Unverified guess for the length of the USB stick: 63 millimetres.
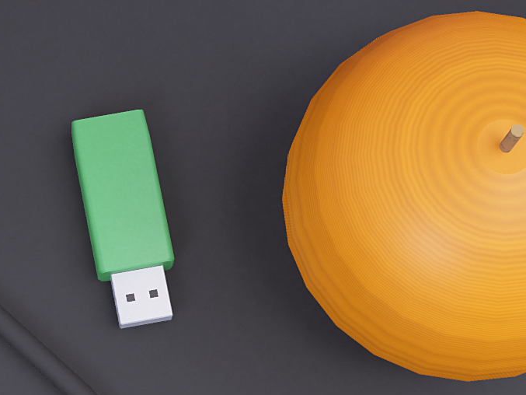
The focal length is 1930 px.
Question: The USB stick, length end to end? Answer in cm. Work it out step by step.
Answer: Distance ≈ 43.6 cm
Endpoints: (106, 115), (146, 323)
Size in pixels = √((146 - 106)² + (323 - 115)²) = 212 px
Real size = distance · size in pixels / focal length = 43.6 · 212 / 1930 = 4.8 cm
